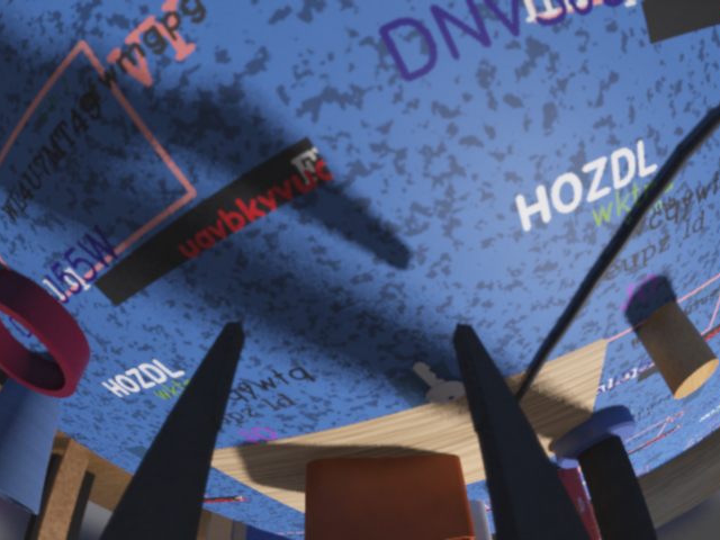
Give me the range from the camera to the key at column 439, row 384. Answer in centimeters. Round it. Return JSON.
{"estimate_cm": 20}
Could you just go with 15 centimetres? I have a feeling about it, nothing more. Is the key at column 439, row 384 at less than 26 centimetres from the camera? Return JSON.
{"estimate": true}
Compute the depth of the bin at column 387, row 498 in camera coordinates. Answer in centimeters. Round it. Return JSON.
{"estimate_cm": 24}
